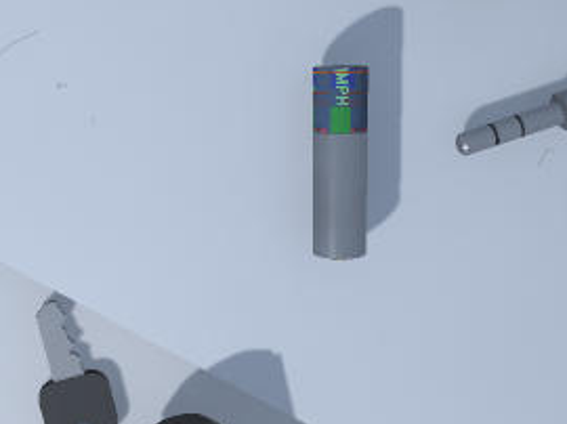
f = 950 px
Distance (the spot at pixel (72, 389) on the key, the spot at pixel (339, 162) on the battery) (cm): 9.4
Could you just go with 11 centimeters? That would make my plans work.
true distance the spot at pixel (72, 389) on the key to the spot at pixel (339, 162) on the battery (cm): 9.4
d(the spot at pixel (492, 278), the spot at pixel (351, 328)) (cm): 4.3
